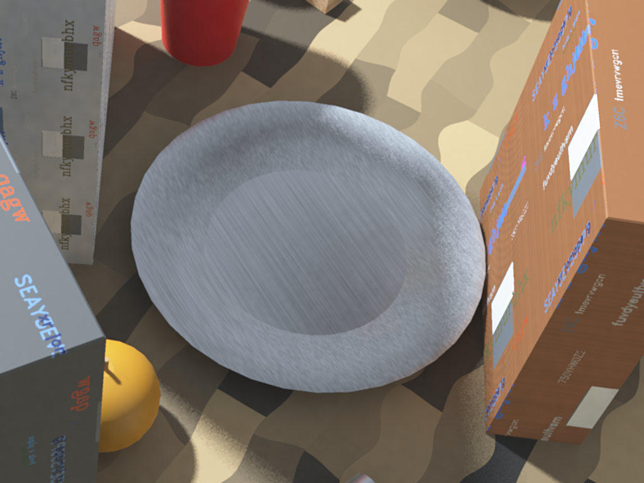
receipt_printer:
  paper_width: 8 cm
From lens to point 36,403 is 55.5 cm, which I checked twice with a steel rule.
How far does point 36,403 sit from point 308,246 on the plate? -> about 48.6 cm
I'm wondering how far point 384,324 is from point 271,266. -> about 9.7 cm
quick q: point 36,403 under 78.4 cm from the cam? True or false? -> true
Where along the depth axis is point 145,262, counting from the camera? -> about 97 cm
